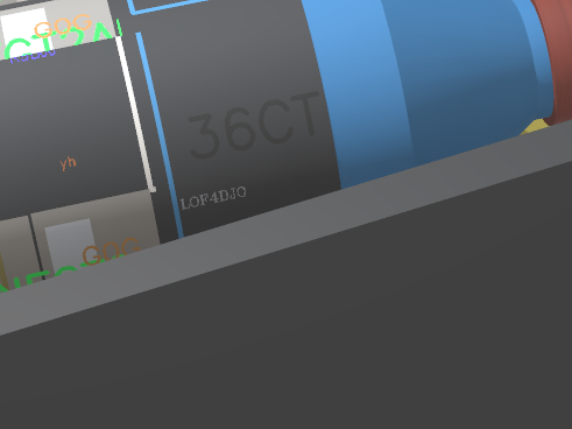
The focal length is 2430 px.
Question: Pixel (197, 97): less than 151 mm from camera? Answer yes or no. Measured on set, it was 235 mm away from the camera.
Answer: no

